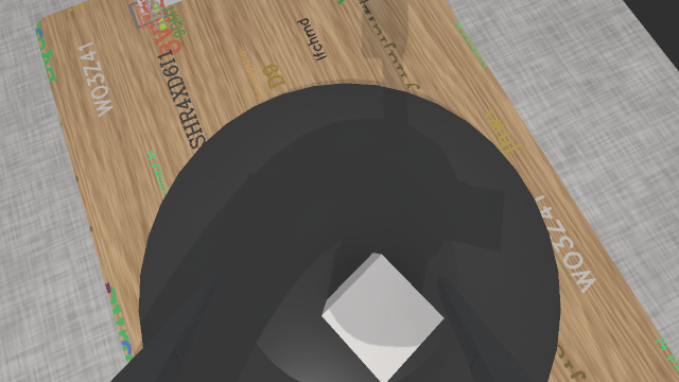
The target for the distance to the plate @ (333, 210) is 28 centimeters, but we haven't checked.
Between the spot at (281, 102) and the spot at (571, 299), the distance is 23 centimeters.
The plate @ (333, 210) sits 19 centimeters from the camera.
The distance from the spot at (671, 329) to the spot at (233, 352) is 27.4 centimeters.
